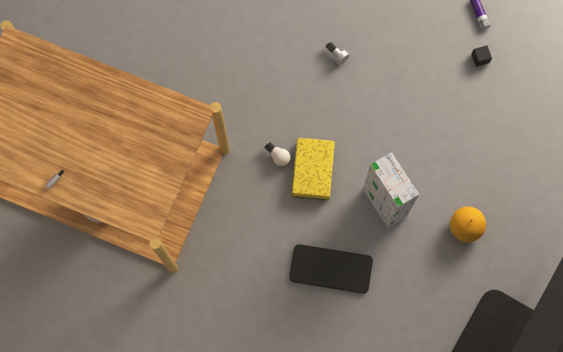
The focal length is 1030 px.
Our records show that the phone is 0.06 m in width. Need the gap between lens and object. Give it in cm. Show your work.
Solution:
True size = 6.0 cm (from the question)
Edge pixels: (328, 288), (334, 250)
Apparent size = sqrt((334 - 328)^2 + (288 - 250)^2) = 38 px
Depth = focal length * true size / apparent size = 1030 * 6.0 / 38 = 162.6 cm
